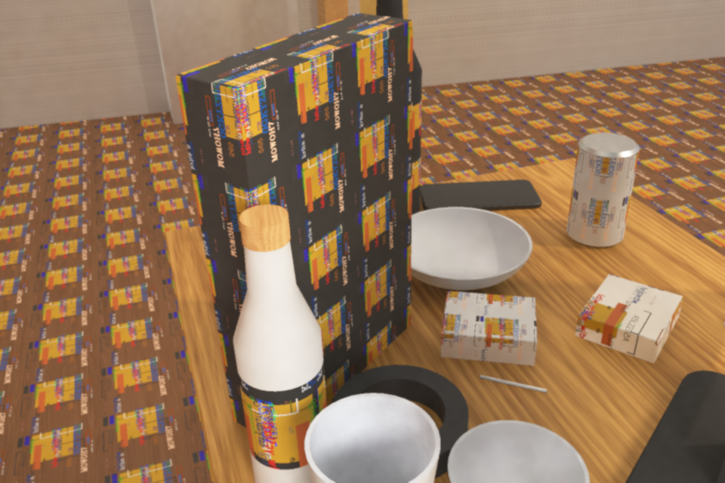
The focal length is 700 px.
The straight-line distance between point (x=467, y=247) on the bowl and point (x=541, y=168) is 264 mm.
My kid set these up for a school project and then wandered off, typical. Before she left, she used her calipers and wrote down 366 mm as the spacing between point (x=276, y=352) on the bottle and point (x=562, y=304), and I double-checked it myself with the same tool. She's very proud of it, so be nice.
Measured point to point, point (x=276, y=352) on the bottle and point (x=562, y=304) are 366 mm apart.
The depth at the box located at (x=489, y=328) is 622 mm.
